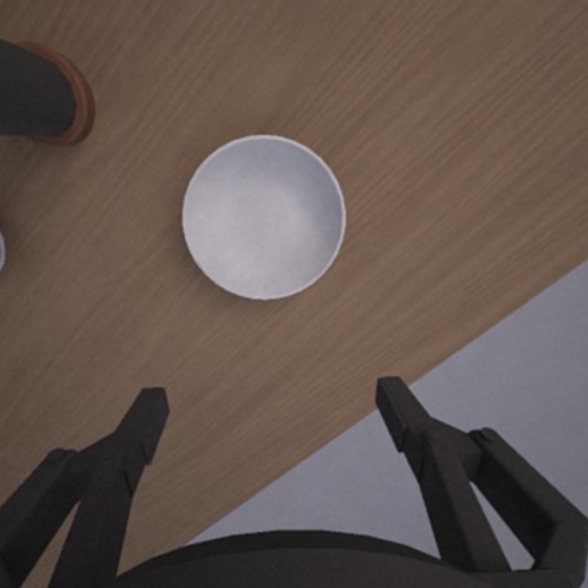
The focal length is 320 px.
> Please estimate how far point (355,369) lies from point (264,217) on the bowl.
26.2 cm
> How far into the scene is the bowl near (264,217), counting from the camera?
37.9 cm
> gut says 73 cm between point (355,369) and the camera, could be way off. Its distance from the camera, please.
48.5 cm
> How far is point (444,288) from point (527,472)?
38.8 cm
